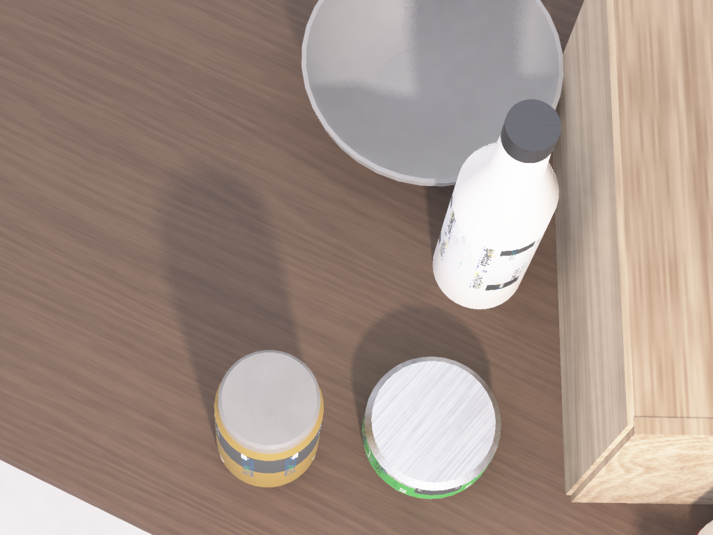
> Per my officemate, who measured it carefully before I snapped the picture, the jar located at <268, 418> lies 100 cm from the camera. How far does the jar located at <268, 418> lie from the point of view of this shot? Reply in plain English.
From what you told me, 100 cm.
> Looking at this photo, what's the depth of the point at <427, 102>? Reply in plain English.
The depth is 118.3 cm.
